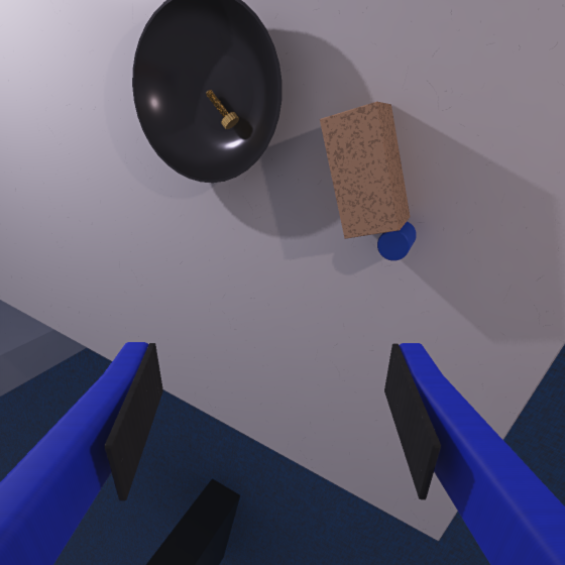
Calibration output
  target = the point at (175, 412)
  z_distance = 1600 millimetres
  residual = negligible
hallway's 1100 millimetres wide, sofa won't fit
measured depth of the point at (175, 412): 1600 millimetres
